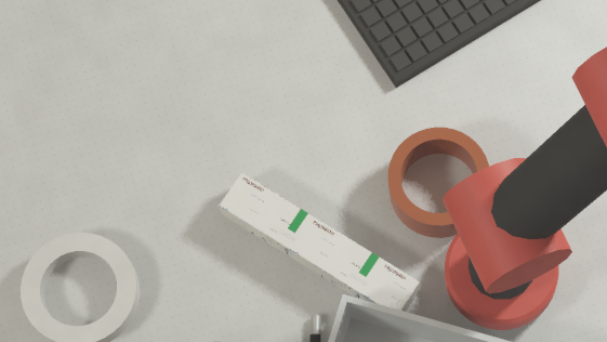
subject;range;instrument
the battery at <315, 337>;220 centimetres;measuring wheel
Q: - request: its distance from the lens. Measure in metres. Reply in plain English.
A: Along the camera's viewing axis, the battery at <315, 337> is 2.2 metres out.
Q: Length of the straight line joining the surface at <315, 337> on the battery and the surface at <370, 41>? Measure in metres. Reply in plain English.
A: The straight-line distance between the surface at <315, 337> on the battery and the surface at <370, 41> is 0.37 metres.
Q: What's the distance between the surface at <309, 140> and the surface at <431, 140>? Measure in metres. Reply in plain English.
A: The distance from the surface at <309, 140> to the surface at <431, 140> is 0.16 metres.
